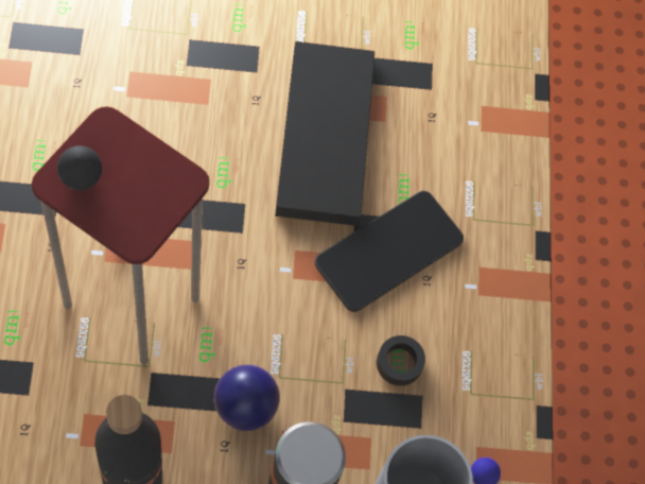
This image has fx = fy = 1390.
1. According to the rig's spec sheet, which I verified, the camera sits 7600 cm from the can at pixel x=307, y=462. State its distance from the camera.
7600 cm can't be right. It looks like about 128.9 cm.
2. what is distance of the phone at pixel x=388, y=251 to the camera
around 150.8 cm
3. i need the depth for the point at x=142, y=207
around 119.7 cm
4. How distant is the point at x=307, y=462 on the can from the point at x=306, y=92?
around 45.9 cm
